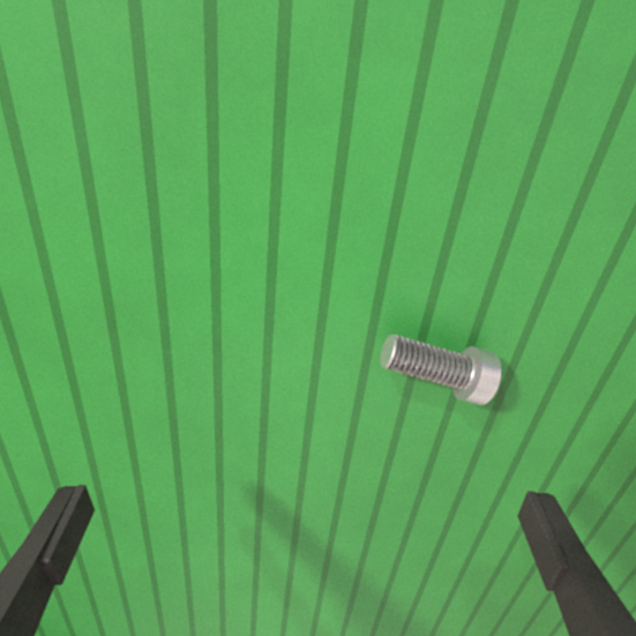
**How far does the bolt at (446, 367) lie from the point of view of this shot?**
130 mm

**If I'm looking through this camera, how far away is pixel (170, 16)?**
95 mm

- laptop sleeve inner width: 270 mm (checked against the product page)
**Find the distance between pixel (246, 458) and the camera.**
166 mm

